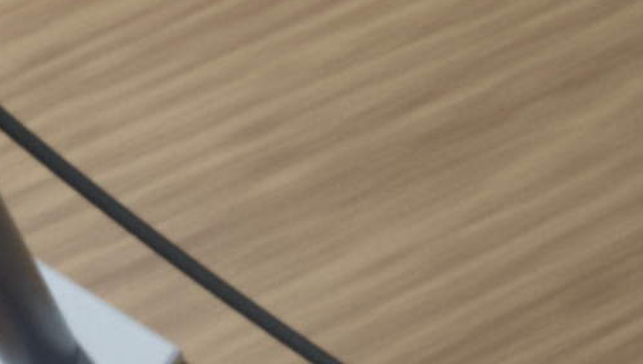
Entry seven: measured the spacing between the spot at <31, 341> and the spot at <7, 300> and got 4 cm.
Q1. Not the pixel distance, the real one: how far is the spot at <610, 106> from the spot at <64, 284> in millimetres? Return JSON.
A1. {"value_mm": 226}

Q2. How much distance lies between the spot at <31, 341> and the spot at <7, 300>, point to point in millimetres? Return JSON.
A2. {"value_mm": 40}

